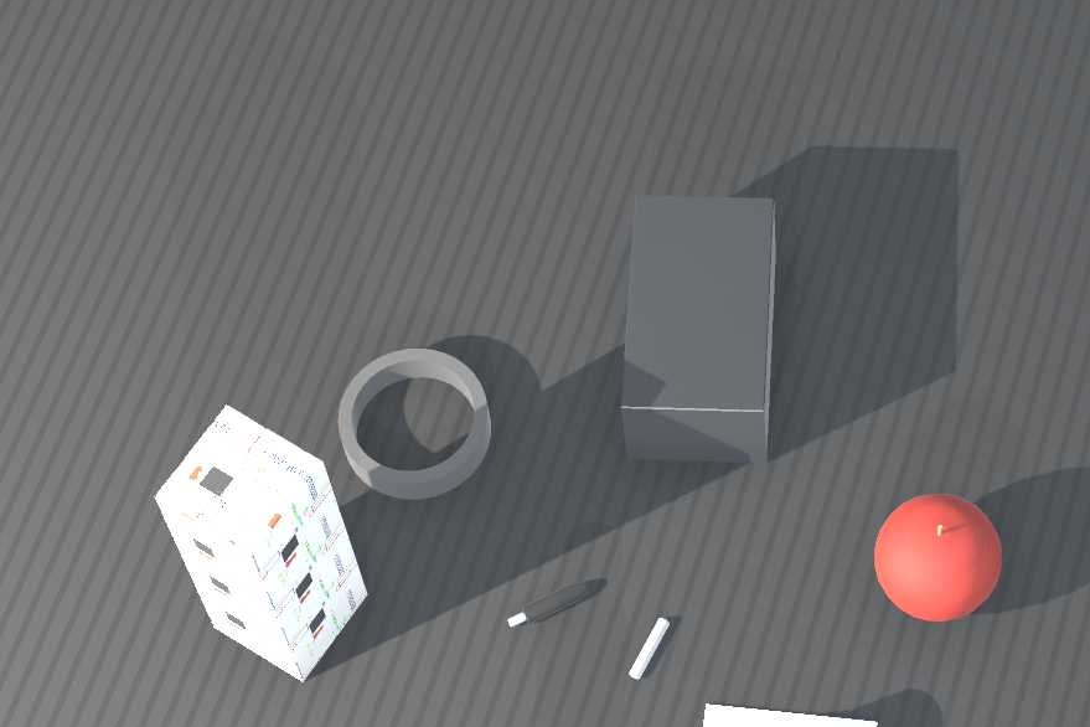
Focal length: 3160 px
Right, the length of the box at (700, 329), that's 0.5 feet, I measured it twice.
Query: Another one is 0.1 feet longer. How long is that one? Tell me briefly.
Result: It works out to 0.6 feet.
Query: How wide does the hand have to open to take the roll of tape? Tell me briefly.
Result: 0.3 feet wide.
